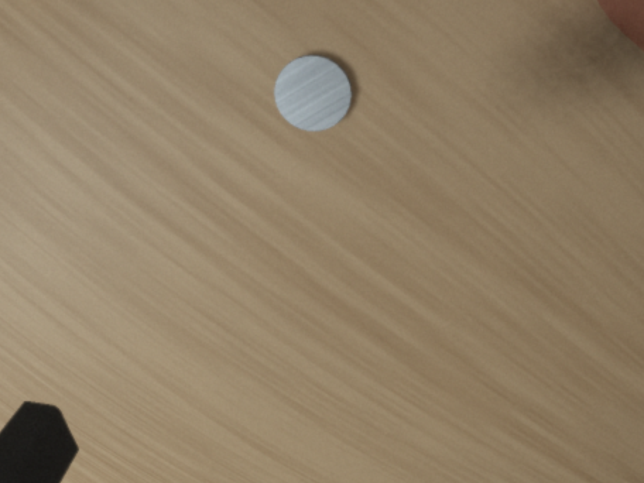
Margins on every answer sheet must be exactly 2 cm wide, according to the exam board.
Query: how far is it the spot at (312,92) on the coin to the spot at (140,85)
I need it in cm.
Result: 5.1
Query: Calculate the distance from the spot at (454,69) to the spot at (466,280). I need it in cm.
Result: 6.5
